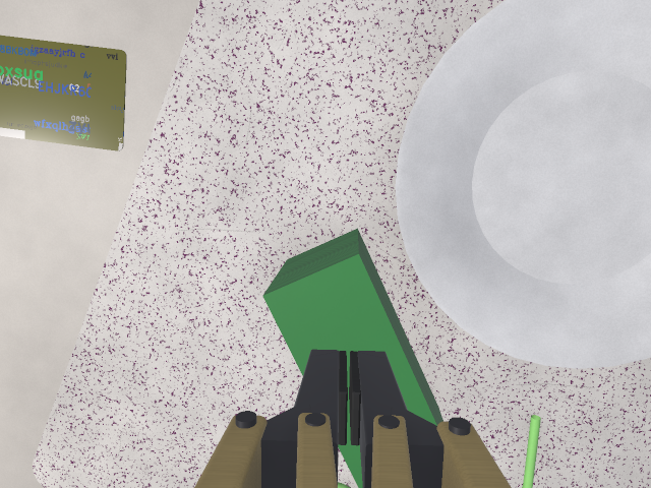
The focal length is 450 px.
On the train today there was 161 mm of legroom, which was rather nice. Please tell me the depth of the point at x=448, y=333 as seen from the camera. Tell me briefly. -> Maybe 263 mm.
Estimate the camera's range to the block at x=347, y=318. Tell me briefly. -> About 192 mm.
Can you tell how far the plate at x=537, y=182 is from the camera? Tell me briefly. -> Roughly 240 mm from the viewpoint.
